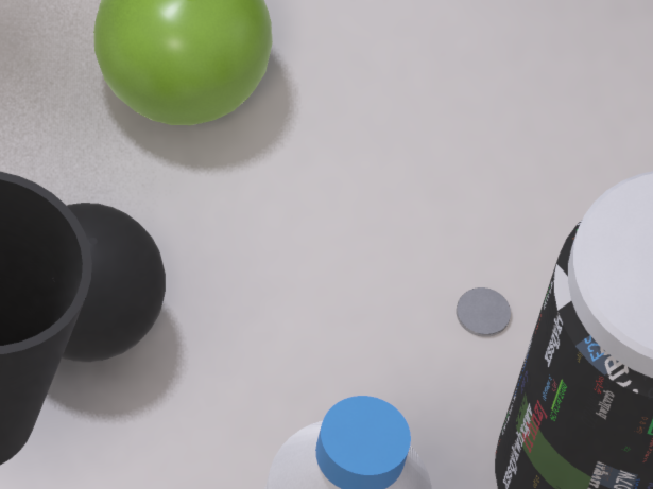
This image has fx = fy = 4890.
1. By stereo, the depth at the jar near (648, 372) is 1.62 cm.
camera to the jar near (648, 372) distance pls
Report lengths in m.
I think there's been a mix-up: it looks like 1.62 metres, not 1.62 cm.
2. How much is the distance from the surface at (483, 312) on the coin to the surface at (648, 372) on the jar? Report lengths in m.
approximately 0.18 metres
